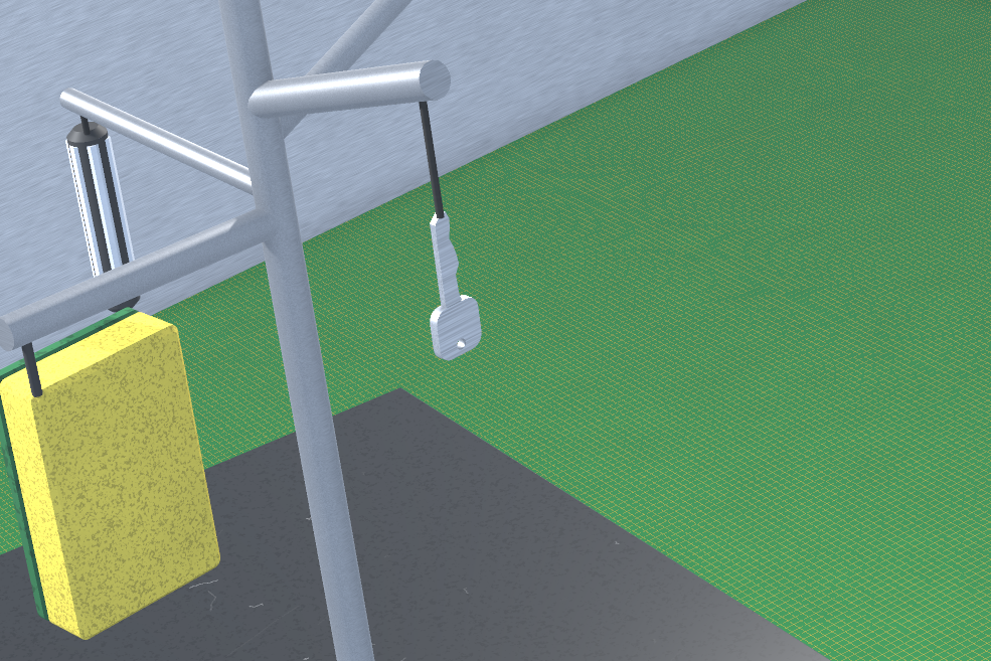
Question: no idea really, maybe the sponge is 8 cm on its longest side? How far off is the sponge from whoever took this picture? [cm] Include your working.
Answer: Physical span ≈ 10.3 cm
Endpoints: (77, 332), (137, 610)
Apparent span = sqrt((137 - 77)^2 + (610 - 332)^2) = 284 px
Focal length ≈ 3230 px
Distance from the camera = focal length * physical span / apparent span = 3230 * 10.3 / 284 = 117.1 cm
